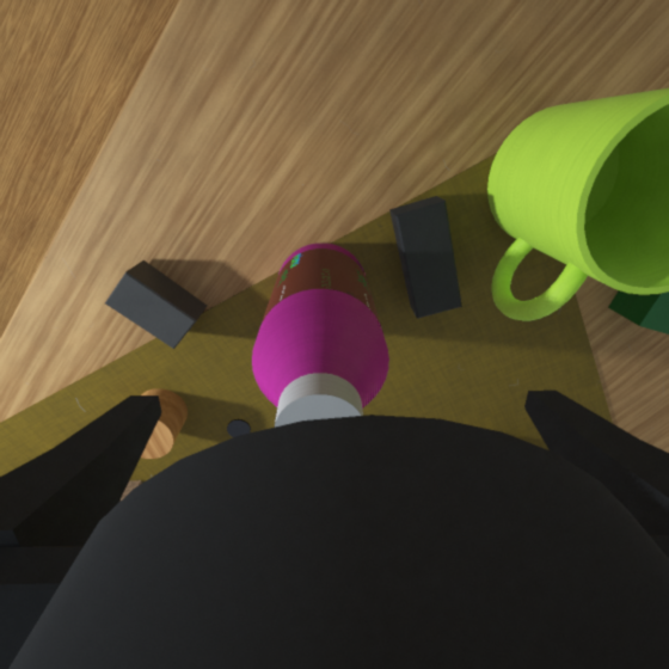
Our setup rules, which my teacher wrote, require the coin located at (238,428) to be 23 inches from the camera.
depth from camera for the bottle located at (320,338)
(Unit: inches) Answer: 6 inches
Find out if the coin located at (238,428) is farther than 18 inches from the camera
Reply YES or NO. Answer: NO
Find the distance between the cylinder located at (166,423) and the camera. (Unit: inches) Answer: 11 inches
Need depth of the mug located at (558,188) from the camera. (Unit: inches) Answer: 7 inches
